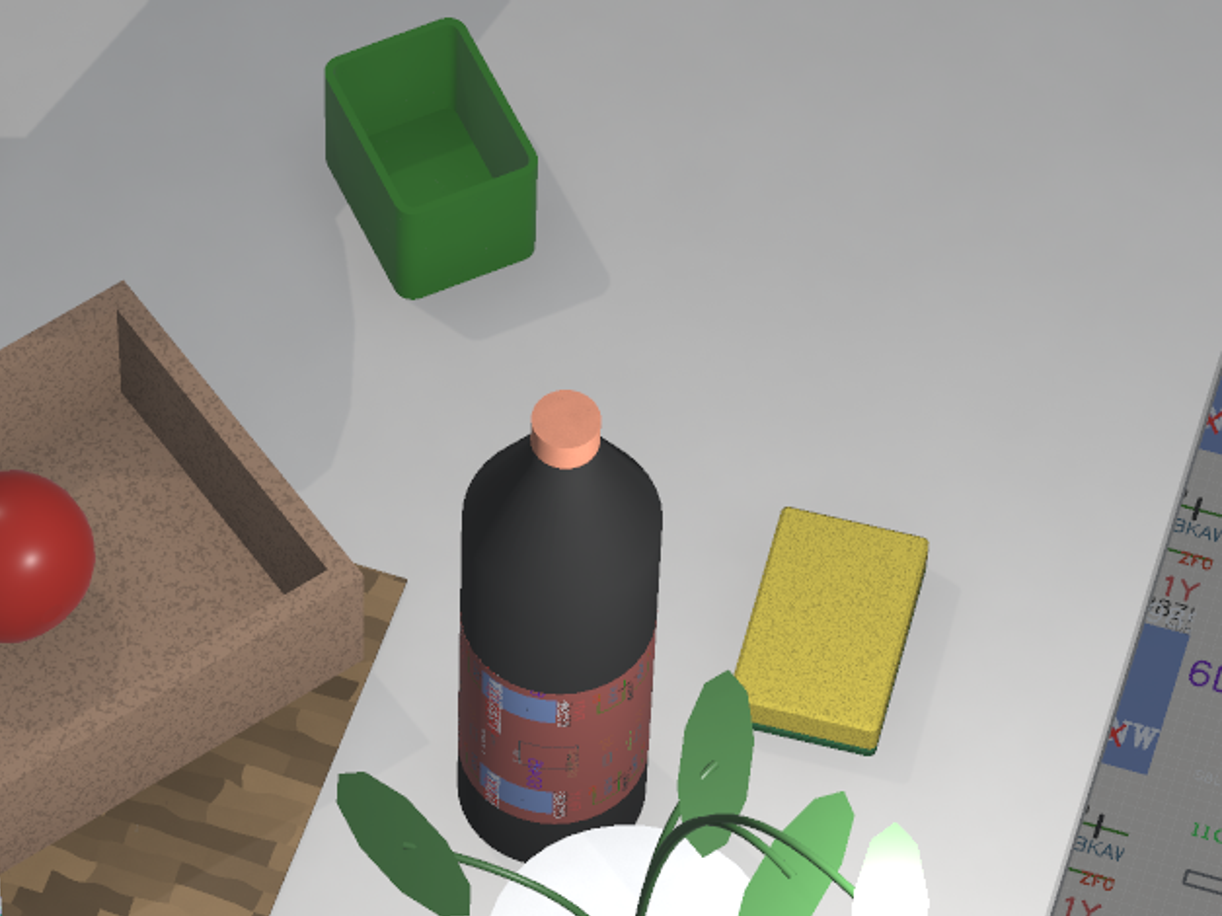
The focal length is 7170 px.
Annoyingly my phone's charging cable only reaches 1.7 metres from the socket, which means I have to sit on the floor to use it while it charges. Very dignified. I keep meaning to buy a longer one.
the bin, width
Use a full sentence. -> In reality, the bin is 0.09 metres wide.
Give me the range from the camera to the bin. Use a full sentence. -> The depth of the bin is 3.51 metres.
